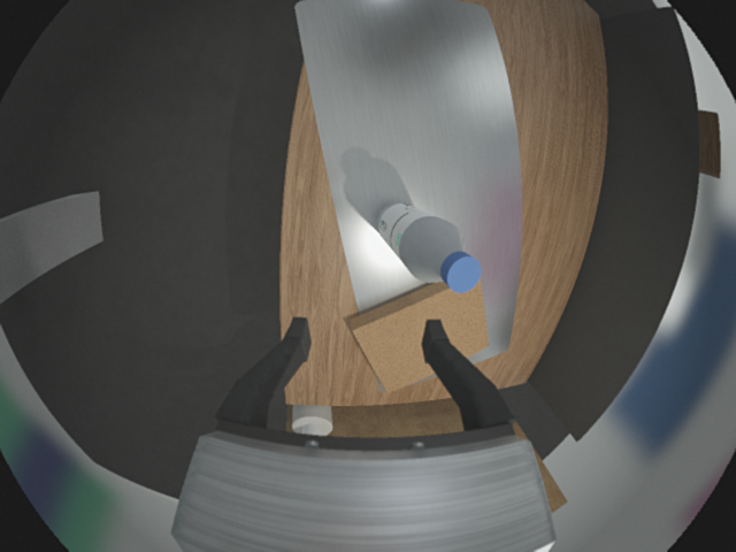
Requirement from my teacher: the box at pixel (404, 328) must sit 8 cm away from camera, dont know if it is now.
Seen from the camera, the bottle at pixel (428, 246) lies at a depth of 21 cm.
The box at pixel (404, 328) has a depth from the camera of 38 cm.
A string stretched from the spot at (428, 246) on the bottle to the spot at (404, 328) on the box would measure 21 cm.
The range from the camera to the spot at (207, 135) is 72 cm.
